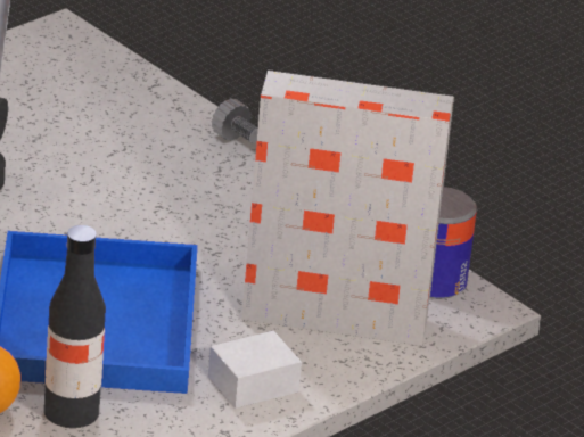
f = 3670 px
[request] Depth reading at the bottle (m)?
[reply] 3.9 m
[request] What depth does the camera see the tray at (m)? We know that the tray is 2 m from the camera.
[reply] 2 m
